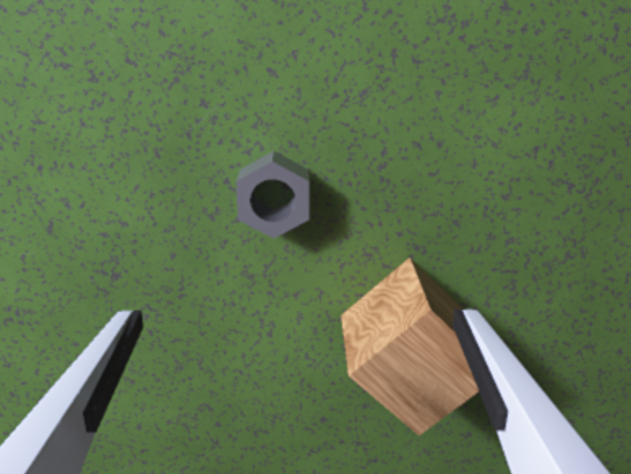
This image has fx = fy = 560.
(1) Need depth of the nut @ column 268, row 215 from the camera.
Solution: Around 20.7cm
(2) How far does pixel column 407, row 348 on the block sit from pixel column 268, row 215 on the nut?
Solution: Around 6.8cm
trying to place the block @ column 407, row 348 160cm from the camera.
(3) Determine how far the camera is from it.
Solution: Around 19.7cm
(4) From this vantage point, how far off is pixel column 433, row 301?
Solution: Around 20.4cm
